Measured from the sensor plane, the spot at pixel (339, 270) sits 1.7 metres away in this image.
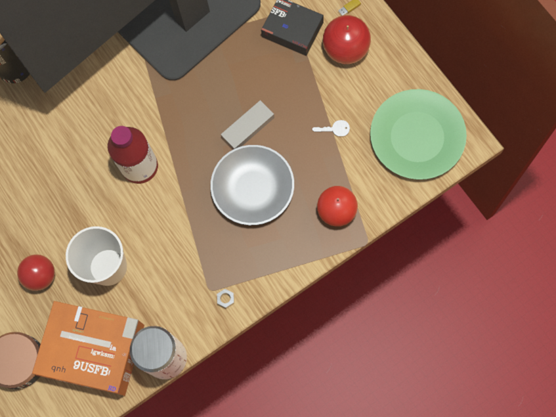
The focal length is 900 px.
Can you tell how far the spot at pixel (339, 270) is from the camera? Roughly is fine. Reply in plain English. According to the information above, 1.7 metres.
